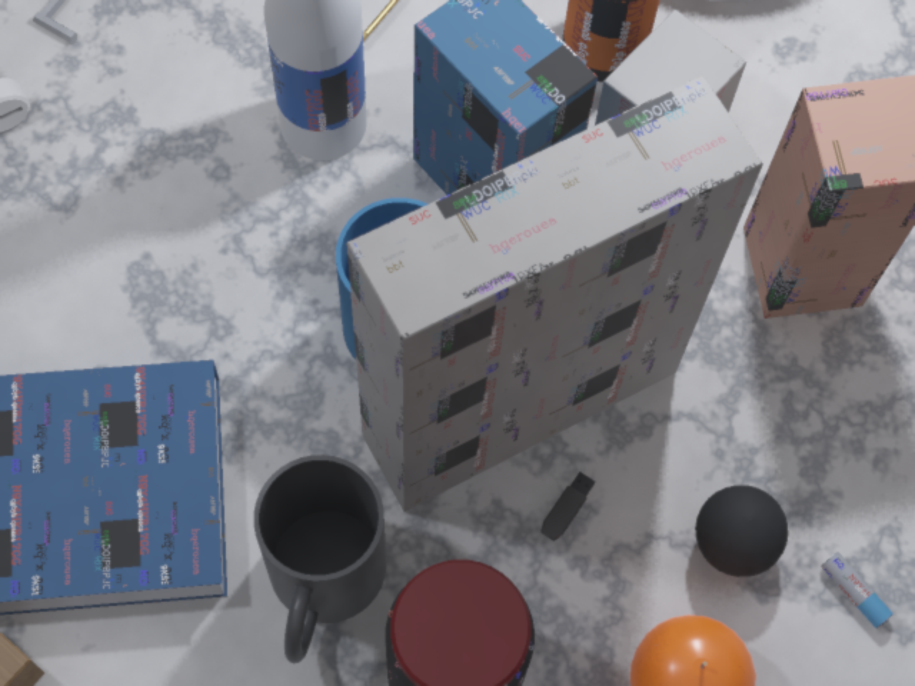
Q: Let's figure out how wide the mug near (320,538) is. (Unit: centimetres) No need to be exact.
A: 7 cm
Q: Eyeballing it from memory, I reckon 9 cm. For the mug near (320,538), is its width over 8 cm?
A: no
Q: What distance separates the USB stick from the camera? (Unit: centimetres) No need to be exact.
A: 103 cm
